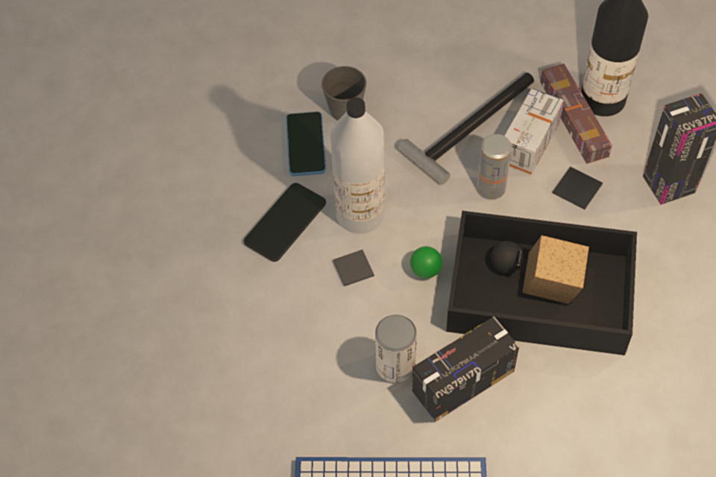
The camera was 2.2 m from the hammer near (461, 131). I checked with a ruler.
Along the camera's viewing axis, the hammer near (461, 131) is 2.2 m out.
